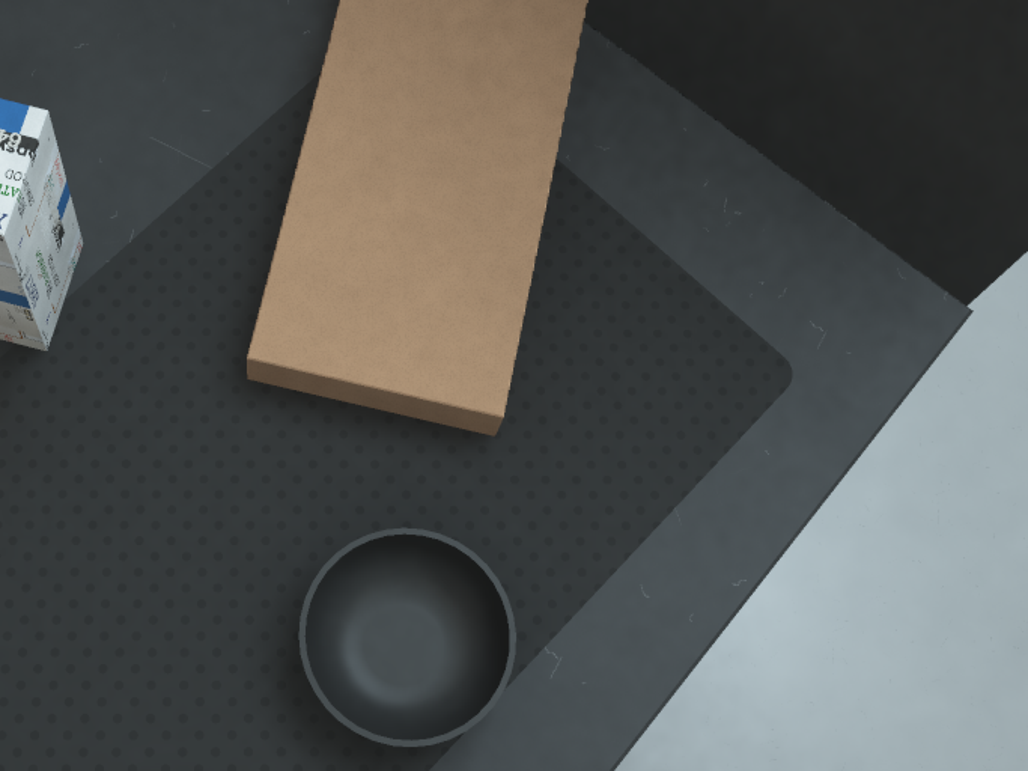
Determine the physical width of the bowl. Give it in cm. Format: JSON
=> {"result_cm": 10.3}
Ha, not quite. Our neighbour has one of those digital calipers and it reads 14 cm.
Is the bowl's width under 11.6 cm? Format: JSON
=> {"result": false}
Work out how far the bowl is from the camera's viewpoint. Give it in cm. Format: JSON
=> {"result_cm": 116}
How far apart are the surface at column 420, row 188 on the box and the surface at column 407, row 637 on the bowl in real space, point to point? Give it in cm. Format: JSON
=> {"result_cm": 31.2}
